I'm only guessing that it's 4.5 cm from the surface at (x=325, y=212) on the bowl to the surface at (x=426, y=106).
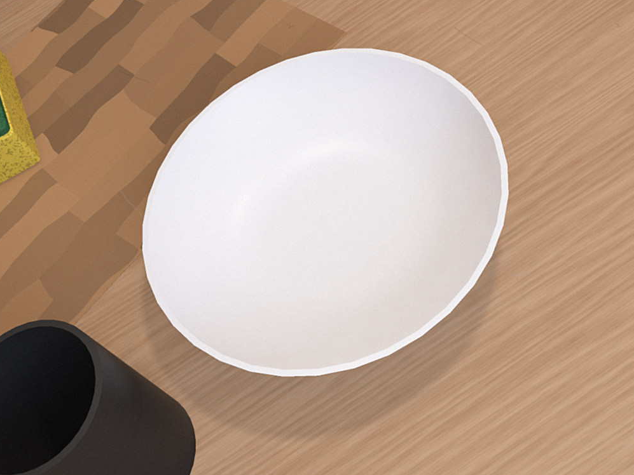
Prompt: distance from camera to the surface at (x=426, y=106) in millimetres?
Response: 440 millimetres

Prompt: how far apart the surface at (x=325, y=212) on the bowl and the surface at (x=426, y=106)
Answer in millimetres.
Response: 77 millimetres

